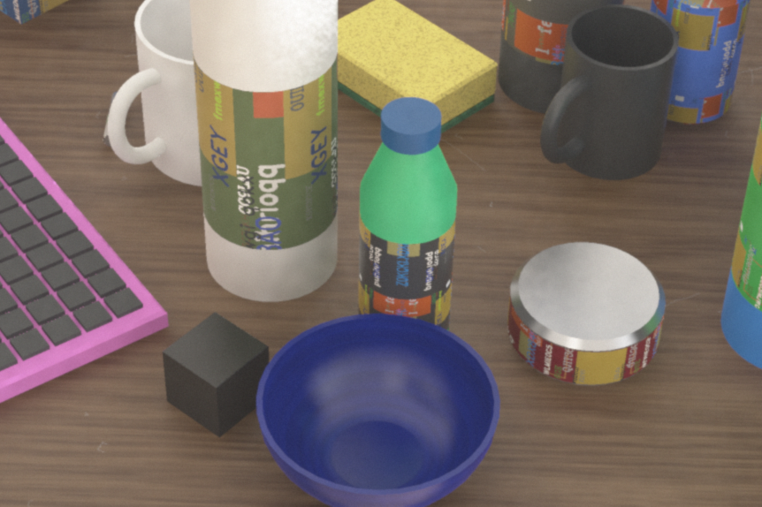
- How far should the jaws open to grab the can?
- 0.083m
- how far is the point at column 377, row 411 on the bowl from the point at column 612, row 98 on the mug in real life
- 0.247m
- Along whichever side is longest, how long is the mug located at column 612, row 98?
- 0.107m
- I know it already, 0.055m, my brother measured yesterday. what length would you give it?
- 0.055m
